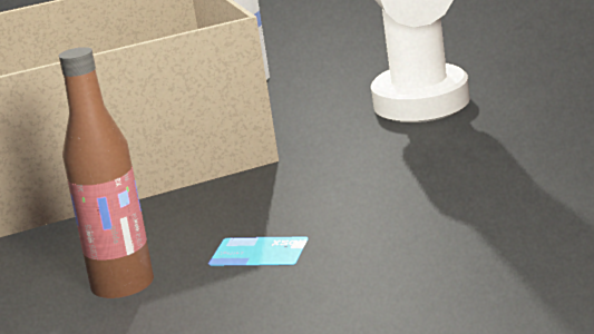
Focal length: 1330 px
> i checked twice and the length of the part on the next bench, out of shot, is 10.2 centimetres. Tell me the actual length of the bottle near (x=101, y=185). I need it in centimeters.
That's around 23.6 centimetres.
